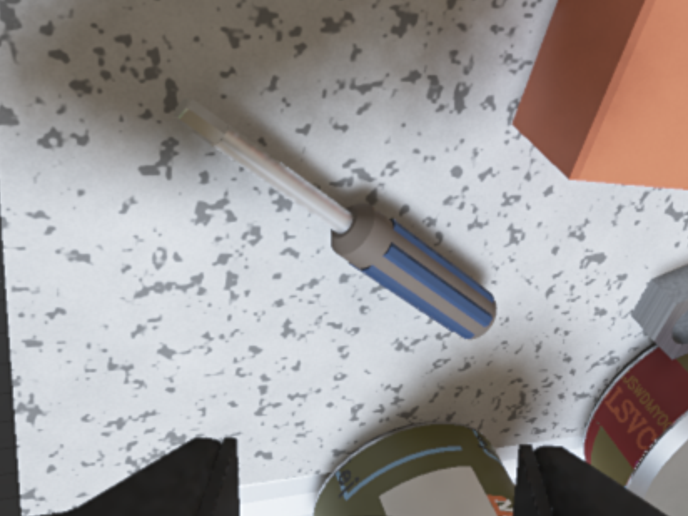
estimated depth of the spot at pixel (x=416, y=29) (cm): 17.6
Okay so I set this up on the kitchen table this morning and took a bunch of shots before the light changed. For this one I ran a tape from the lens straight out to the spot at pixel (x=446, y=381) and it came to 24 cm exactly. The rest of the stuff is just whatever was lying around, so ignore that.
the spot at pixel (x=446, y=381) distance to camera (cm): 24
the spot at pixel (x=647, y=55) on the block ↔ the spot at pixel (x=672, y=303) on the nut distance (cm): 10.2
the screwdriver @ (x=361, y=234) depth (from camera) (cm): 18.1
